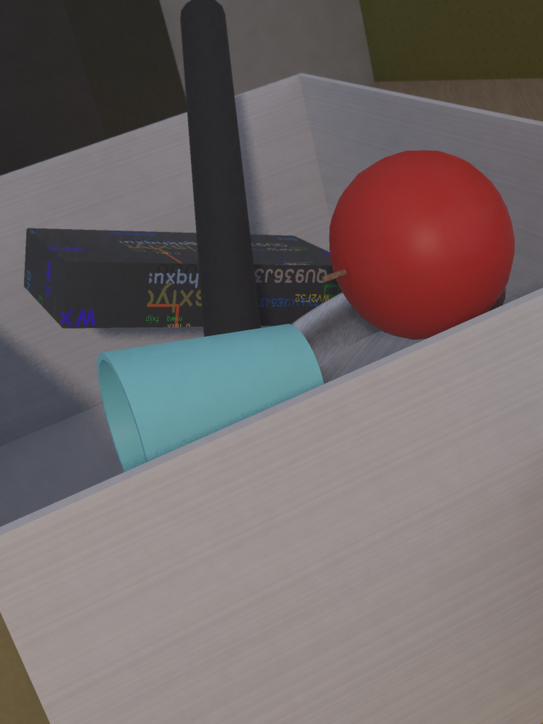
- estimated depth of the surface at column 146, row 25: 213.4 centimeters.
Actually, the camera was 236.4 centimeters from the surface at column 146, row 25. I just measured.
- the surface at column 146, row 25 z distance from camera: 236.4 centimeters.
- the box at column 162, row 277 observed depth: 61.6 centimeters.
